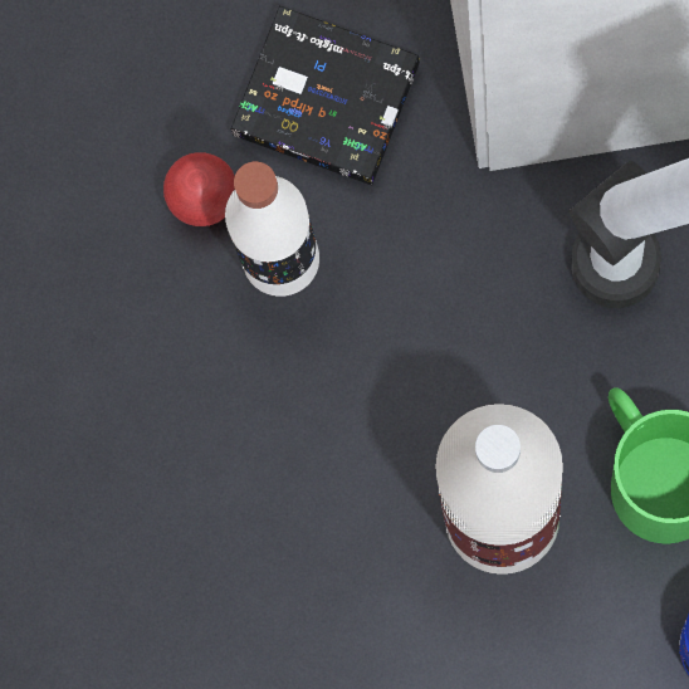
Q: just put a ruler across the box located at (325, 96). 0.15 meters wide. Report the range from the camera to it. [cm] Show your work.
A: Physical size = 15.0 cm (as stated)
Edges: (254, 69), (396, 121)
Apparent size = √((396 − 254)² + (121 − 69)²) = 151 px
Focal length ≈ 3170 px
Distance = focal length × physical size / apparent size = 3170 × 15.0 / 151 = 314.9 cm
